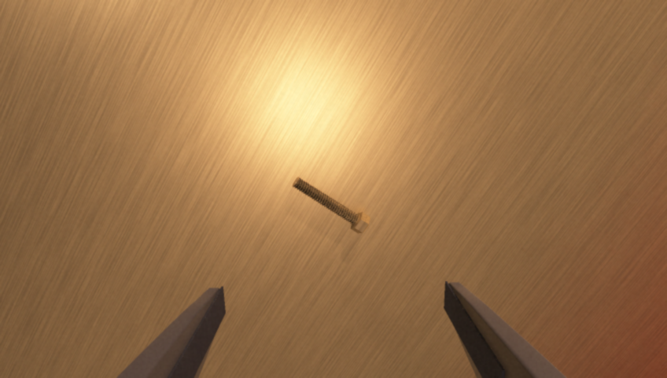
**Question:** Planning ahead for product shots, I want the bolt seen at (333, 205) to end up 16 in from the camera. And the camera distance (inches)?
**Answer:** 7.3 in.

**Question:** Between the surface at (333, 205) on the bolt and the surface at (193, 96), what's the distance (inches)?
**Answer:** 3.3 in.

